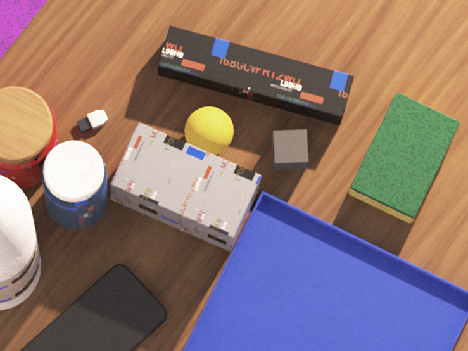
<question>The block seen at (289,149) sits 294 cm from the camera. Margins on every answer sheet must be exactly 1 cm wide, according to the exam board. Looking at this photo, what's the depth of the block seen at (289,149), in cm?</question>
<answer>294 cm</answer>
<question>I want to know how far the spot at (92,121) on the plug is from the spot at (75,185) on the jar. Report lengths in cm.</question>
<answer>18 cm</answer>
